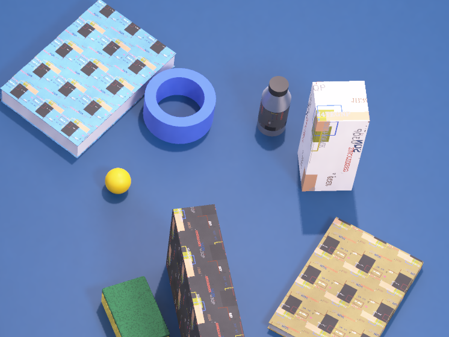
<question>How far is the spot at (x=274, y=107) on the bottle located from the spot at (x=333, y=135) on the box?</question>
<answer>0.15 metres</answer>
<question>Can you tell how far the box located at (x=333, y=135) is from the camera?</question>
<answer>2.96 metres</answer>
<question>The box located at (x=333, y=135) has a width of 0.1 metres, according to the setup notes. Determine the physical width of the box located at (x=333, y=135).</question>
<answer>0.1 metres</answer>
